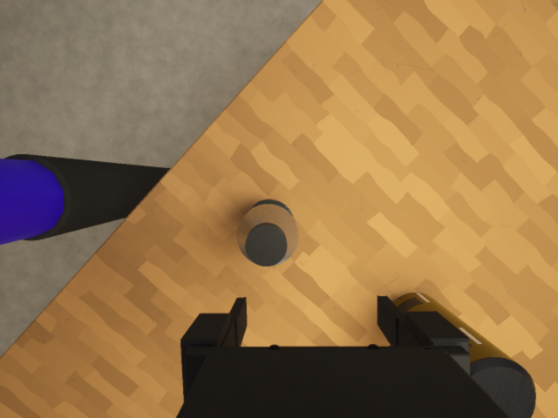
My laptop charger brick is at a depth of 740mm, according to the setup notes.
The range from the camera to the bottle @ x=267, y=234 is 194mm.
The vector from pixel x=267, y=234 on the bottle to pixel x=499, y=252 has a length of 285mm.
